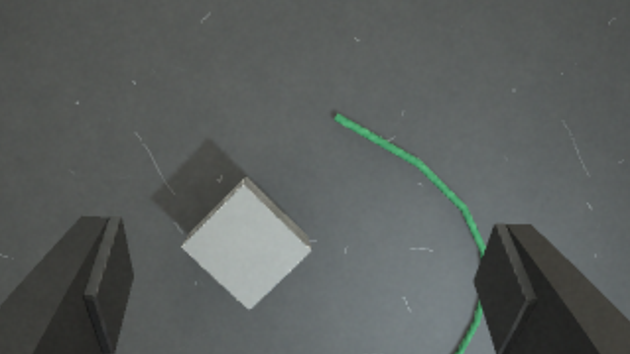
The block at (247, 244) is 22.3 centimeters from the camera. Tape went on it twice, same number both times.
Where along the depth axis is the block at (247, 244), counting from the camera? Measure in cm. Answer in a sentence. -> Along the camera's viewing axis, the block at (247, 244) is 22.3 centimeters out.
